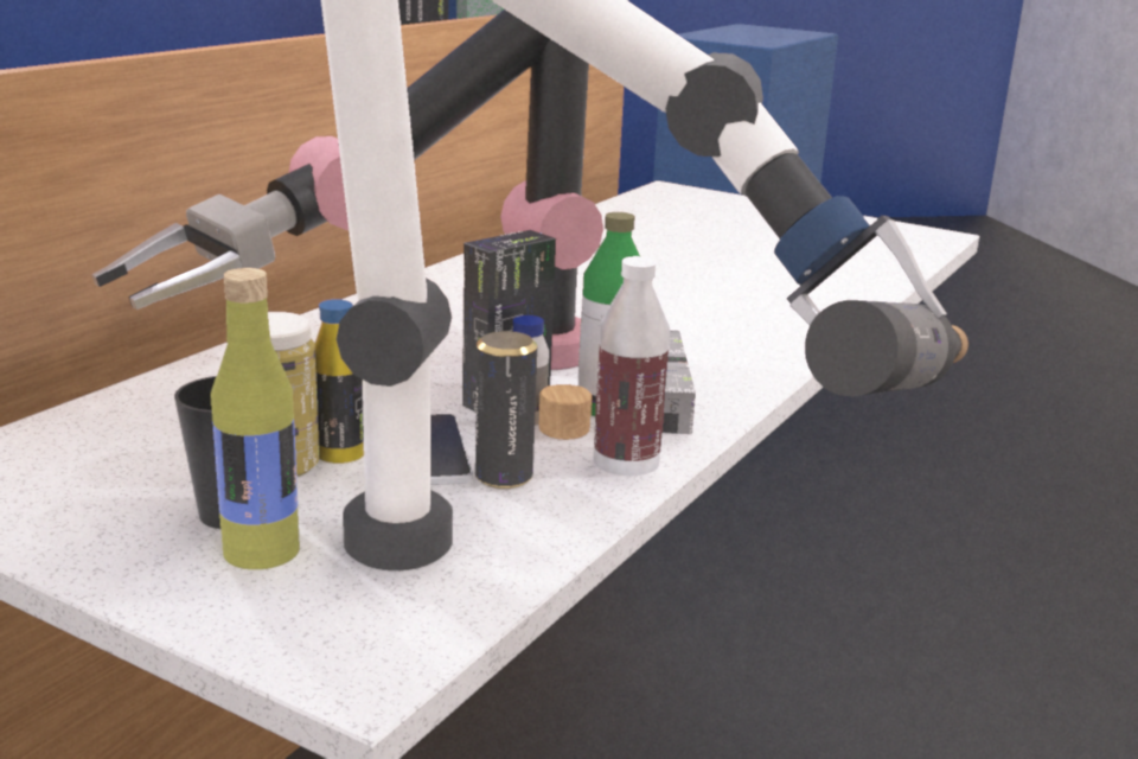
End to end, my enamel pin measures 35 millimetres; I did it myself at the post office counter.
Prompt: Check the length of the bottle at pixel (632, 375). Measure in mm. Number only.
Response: 203

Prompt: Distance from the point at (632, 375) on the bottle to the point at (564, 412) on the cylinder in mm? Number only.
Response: 116

